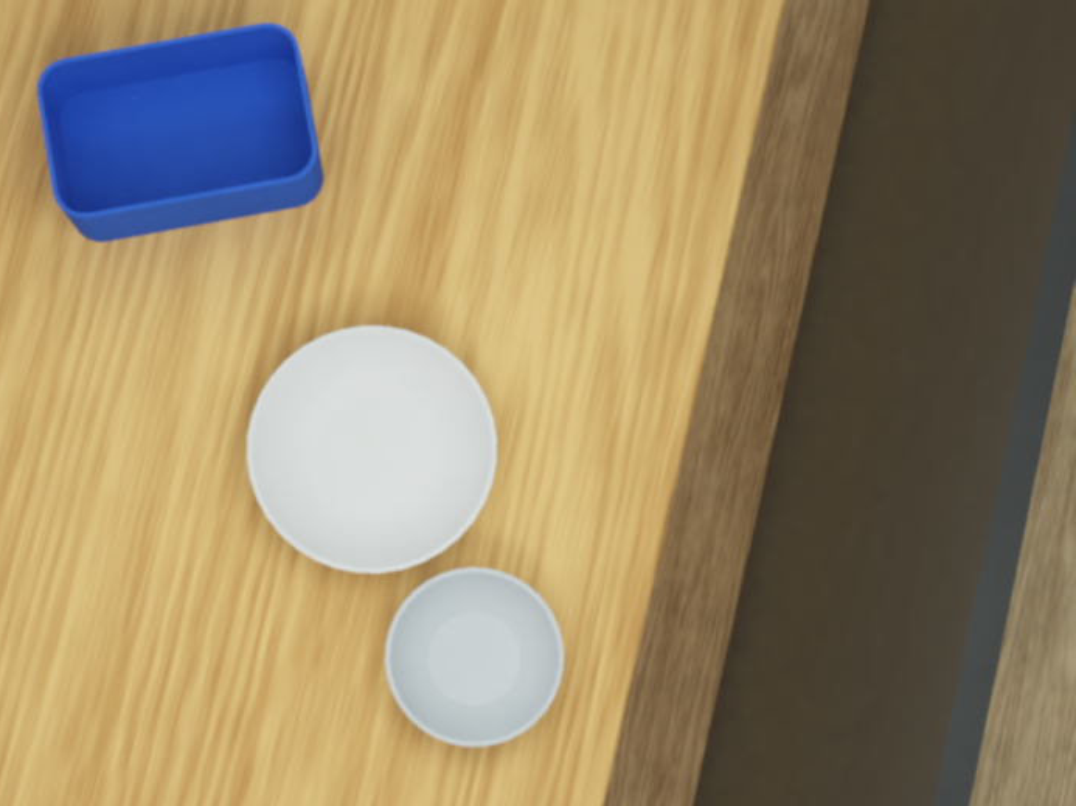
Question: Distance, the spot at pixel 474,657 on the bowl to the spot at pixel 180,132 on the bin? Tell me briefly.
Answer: Just about 0.43 meters.

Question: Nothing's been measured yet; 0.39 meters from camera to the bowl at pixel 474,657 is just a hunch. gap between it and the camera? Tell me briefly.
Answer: Depth: 1.41 meters.

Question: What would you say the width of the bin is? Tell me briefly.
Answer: My estimate is 0.13 meters.

